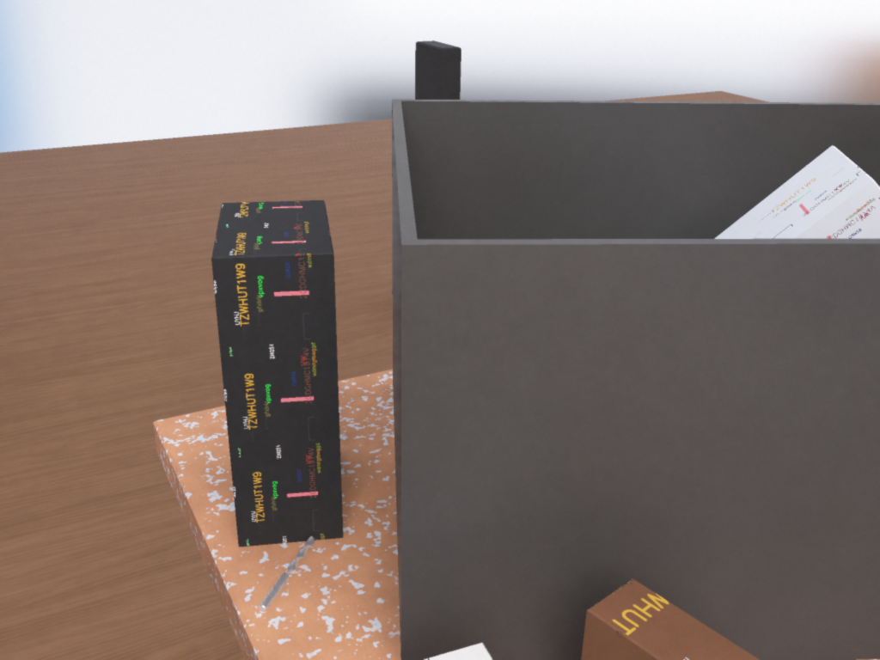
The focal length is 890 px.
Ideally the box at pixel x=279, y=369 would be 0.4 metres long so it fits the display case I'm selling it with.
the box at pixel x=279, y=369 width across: 0.06 metres
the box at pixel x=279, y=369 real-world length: 0.198 metres
